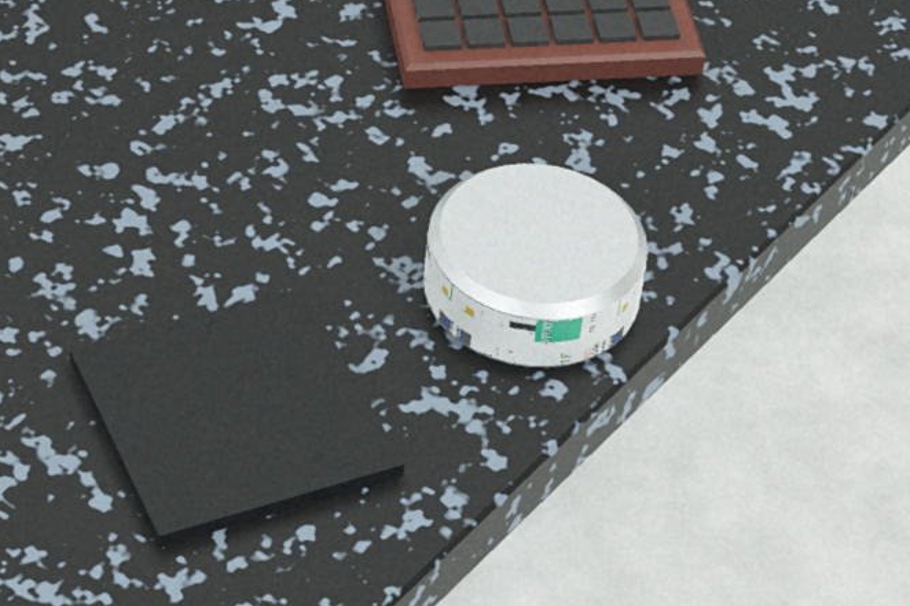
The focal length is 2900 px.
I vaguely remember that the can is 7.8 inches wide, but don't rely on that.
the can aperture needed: 3.3 inches
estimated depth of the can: 43.8 inches
